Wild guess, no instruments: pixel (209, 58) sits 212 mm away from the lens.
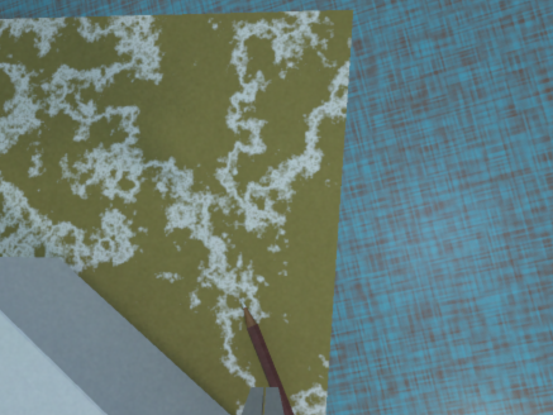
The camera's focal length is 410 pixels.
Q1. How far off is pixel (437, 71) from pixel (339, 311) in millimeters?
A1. 151

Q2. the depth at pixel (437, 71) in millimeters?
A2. 247

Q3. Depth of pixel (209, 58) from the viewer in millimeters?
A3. 271

